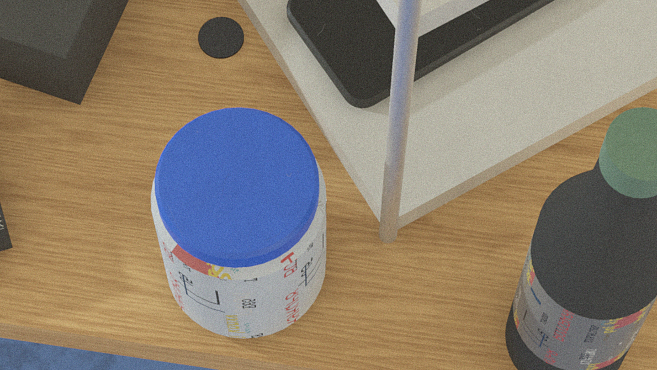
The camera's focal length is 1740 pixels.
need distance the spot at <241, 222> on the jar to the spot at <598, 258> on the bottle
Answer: 16 cm.
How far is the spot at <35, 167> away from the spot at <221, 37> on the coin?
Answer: 12 cm.
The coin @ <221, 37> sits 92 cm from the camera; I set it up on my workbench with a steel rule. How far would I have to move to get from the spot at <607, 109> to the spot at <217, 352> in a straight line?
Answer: 23.6 cm.
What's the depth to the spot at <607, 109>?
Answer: 89.6 cm.
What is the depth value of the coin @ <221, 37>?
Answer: 92 cm.
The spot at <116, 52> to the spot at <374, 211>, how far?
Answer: 16.3 cm.
